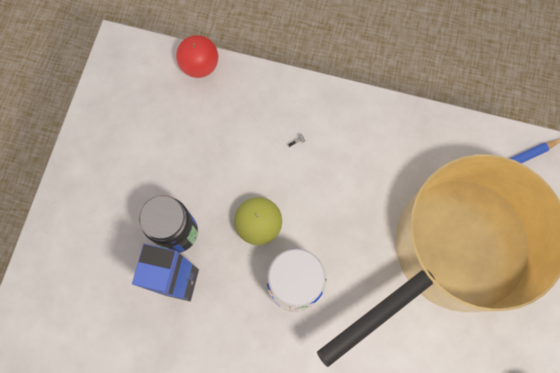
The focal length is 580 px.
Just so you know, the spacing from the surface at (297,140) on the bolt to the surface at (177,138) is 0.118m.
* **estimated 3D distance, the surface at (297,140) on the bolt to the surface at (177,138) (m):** 0.118
